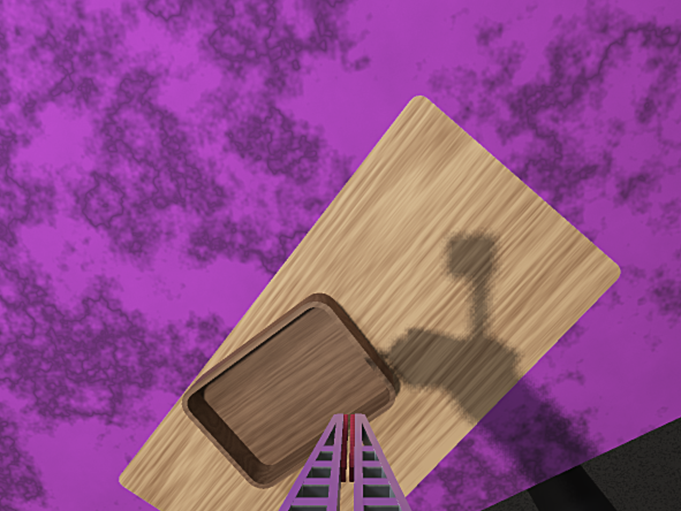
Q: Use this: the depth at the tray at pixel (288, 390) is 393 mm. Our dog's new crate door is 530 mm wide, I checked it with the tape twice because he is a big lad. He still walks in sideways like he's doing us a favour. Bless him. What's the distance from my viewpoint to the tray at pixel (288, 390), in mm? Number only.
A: 393
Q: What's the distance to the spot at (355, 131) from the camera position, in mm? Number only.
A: 355
